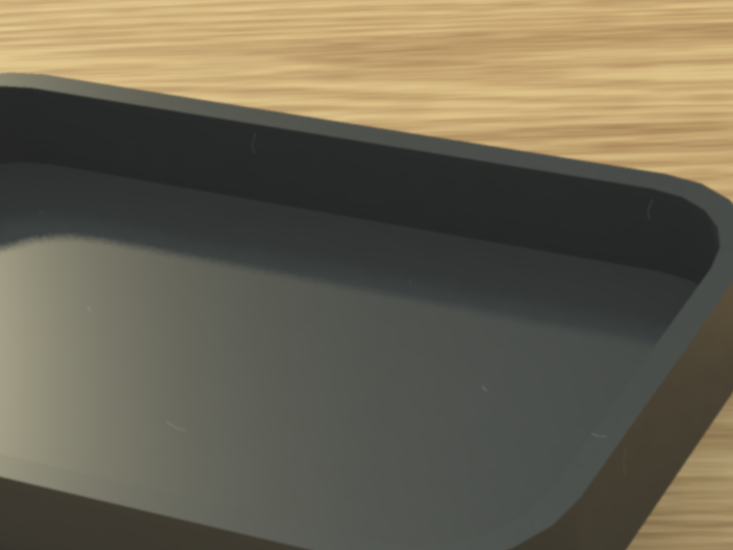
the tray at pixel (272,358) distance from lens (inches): 27
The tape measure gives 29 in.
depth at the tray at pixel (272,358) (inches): 29
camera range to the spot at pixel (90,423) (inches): 29
